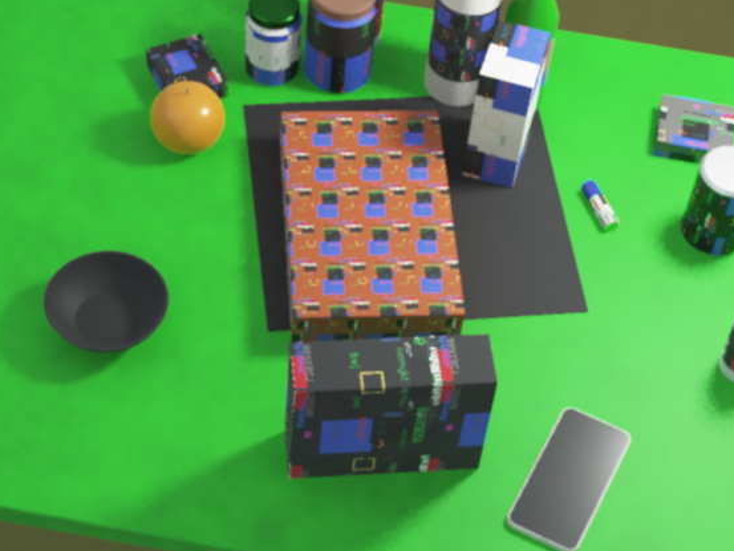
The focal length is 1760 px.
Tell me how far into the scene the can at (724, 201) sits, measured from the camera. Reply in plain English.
Relative to the camera, the can at (724, 201) sits at a depth of 1.92 meters.

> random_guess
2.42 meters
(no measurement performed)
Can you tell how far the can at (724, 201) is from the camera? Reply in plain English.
The can at (724, 201) sits 1.92 meters from the camera.

